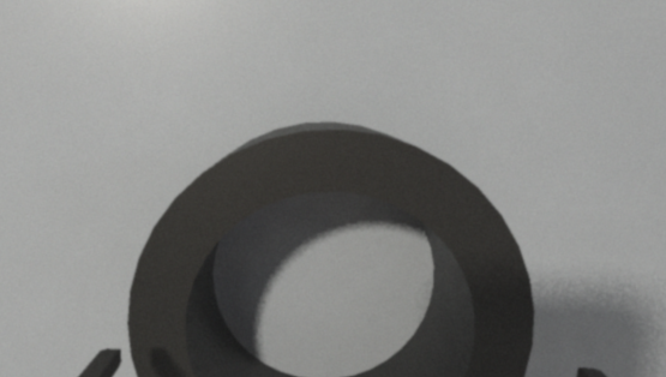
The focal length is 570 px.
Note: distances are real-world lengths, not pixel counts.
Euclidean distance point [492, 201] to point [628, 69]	58 millimeters
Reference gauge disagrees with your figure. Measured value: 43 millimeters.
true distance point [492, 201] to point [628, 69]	43 millimeters
